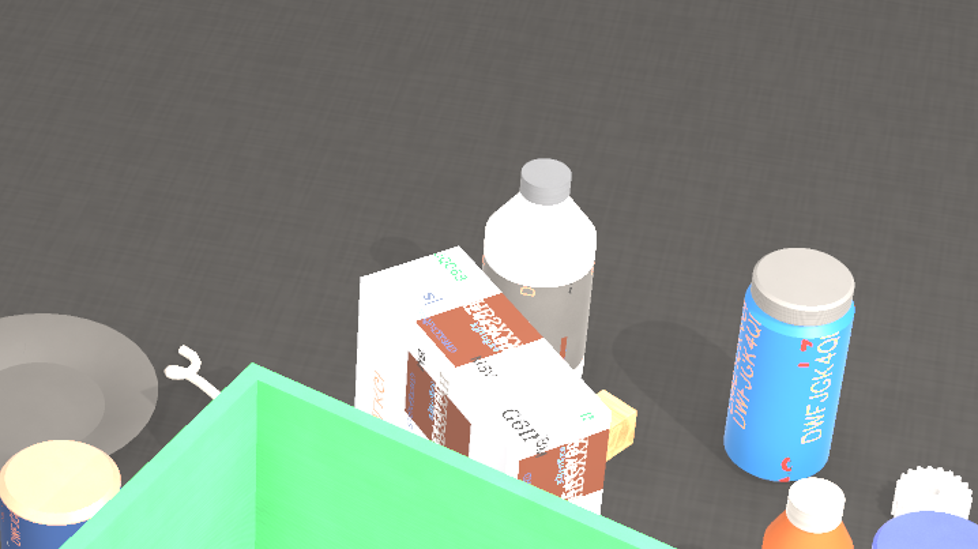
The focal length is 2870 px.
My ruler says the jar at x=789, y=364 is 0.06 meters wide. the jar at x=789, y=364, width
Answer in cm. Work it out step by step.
Physical size = 6.0 cm (given)
There's nothing to calculate: the width is 6.0 cm.
